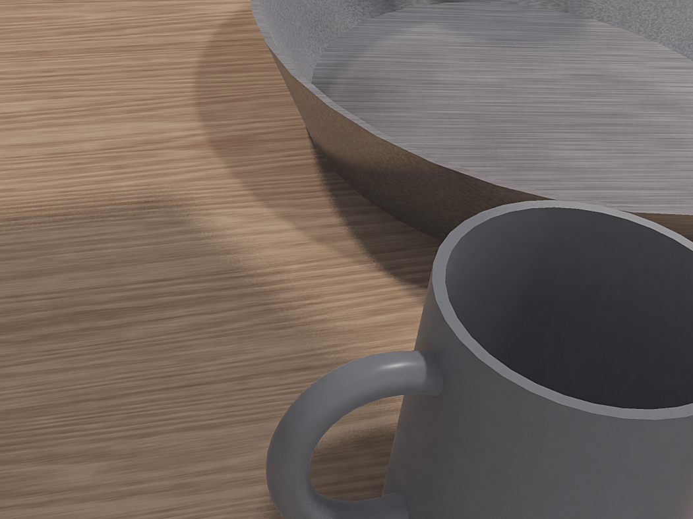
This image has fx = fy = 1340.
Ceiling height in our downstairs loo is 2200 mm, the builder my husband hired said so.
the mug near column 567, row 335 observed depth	356 mm
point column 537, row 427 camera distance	281 mm
